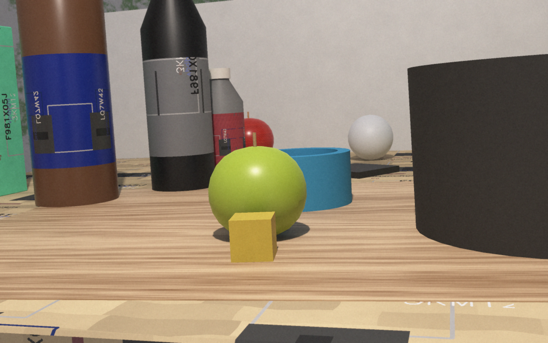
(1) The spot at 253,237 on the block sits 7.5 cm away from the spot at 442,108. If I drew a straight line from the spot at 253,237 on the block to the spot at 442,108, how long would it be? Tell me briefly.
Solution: I'll go with the given 7.5 cm.
